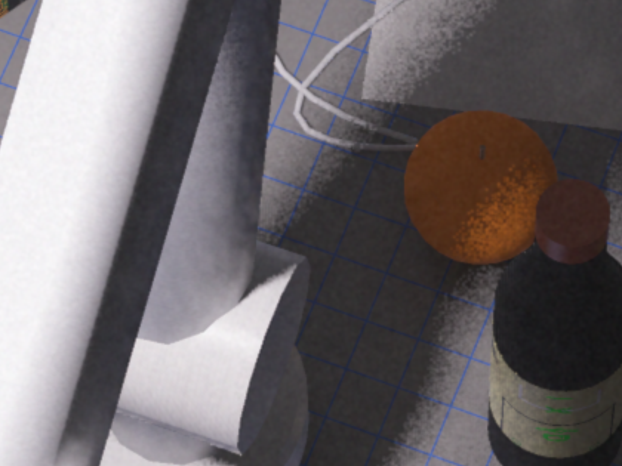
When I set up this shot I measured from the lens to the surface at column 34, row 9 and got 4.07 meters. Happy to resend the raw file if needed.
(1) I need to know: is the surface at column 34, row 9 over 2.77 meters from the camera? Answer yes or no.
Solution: Yes.
